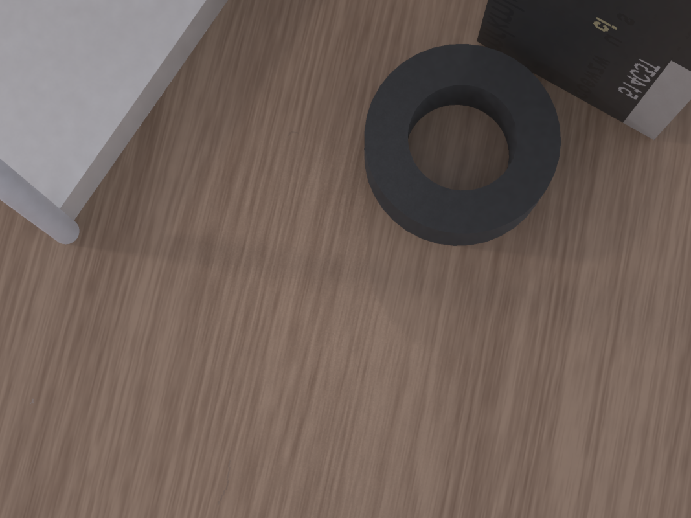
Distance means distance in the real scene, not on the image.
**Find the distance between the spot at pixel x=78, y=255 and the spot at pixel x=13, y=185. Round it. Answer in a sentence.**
The Euclidean distance from the spot at pixel x=78, y=255 to the spot at pixel x=13, y=185 measures 7 centimetres.

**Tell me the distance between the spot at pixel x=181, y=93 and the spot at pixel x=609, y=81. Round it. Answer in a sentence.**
The vector from the spot at pixel x=181, y=93 to the spot at pixel x=609, y=81 has a length of 13 centimetres.

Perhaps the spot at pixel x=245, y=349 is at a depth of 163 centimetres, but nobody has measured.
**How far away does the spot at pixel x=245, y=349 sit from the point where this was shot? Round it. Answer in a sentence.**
Relative to the camera, the spot at pixel x=245, y=349 sits at a depth of 34 centimetres.

